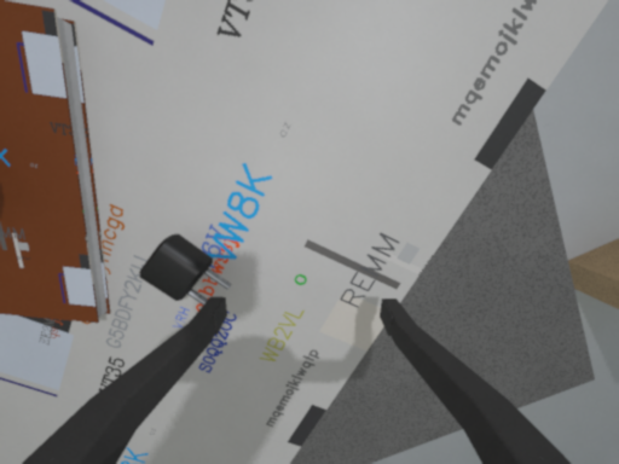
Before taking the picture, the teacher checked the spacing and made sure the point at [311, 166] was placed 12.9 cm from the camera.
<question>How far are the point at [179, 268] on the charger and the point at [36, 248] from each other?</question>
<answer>~8.1 cm</answer>
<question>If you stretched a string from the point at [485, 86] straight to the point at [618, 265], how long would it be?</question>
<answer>~128.9 cm</answer>
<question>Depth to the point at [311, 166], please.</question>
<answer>12.9 cm</answer>
